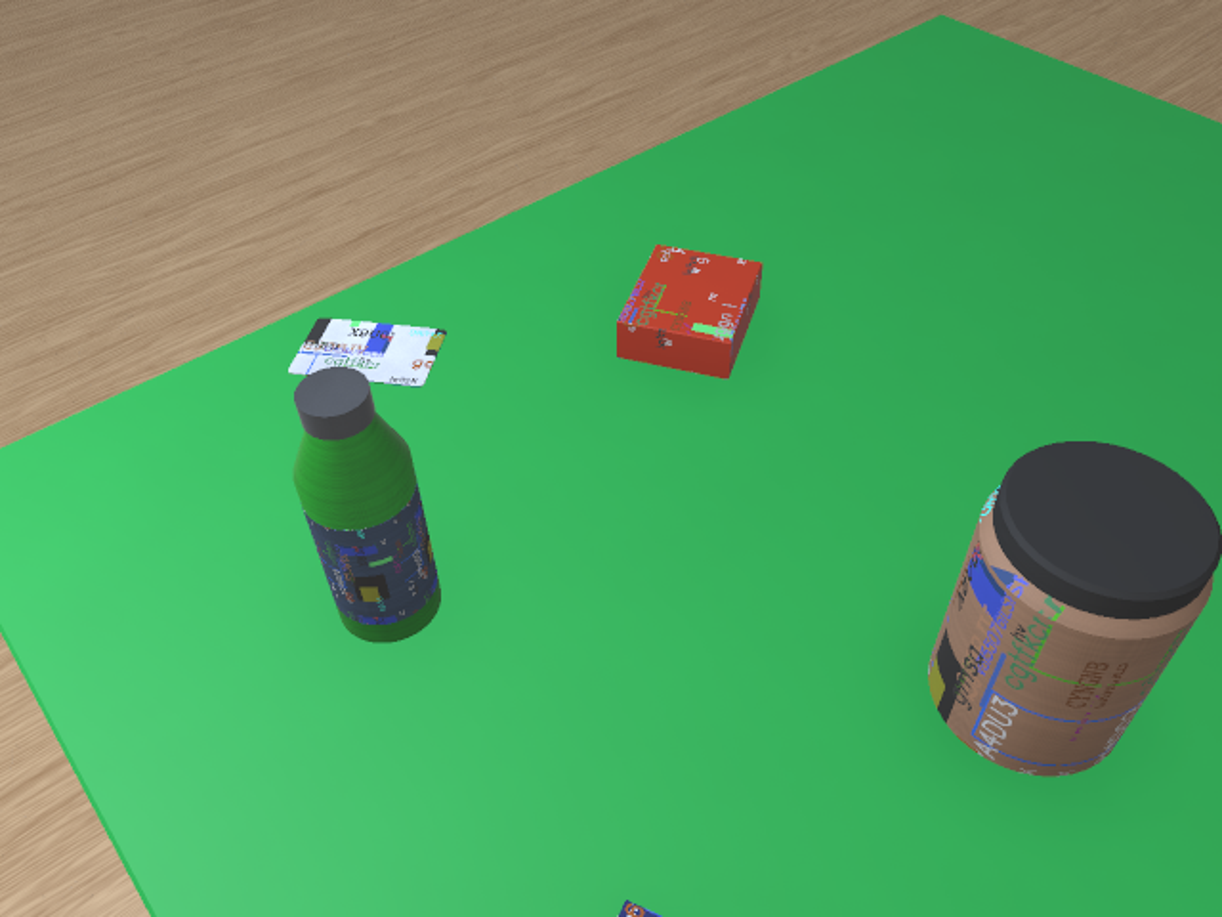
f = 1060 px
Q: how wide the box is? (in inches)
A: Approximately 2.9in
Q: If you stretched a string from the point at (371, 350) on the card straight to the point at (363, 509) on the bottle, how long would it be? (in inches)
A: Approximately 9.4in
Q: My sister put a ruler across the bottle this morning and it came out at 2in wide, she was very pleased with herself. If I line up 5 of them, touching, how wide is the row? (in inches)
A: 10in
